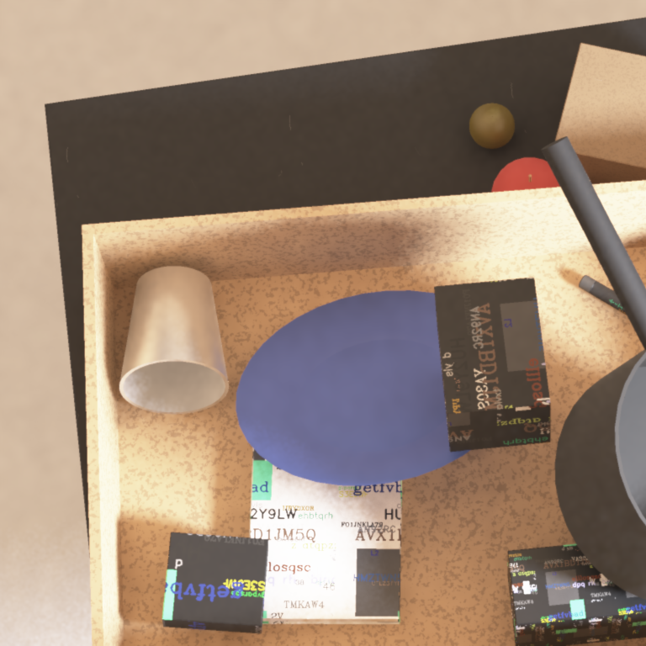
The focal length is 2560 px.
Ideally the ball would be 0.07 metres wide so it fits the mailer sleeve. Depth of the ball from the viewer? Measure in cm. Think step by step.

Real span ≈ 3.9 cm
Edges: (469, 126), (514, 126)
Span in pixels = 514 - 469 = 45 px
Distance = focal length · real span / span in pixels = 2560 · 3.9 / 45 = 221.9 cm
